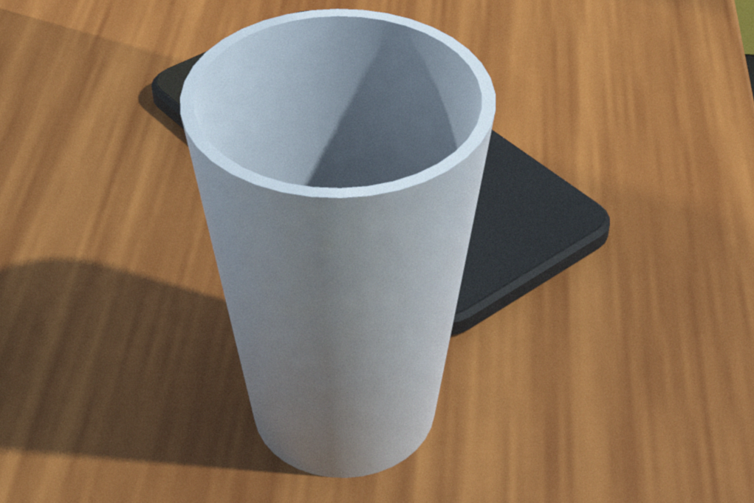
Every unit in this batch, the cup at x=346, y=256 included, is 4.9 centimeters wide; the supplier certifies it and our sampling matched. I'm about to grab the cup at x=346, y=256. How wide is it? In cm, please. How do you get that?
Actual size = 4.9 cm (given)
There's nothing to calculate: the width is 4.9 cm.
